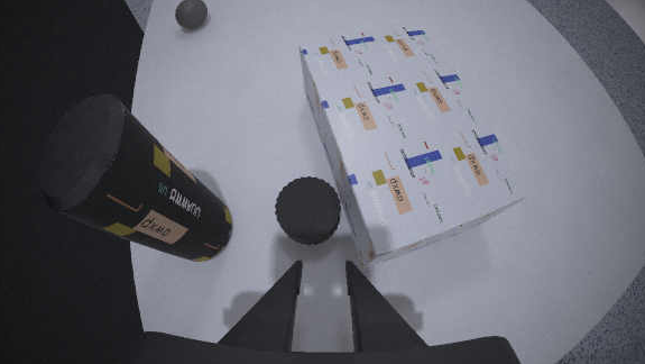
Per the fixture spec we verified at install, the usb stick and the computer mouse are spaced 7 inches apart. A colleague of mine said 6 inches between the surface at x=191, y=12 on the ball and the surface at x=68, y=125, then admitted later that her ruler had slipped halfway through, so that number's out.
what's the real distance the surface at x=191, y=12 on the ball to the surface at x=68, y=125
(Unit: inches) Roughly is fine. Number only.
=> 10
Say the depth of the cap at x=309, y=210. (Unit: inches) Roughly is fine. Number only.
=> 7
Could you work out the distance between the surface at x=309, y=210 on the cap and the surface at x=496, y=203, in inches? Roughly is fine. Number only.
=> 5
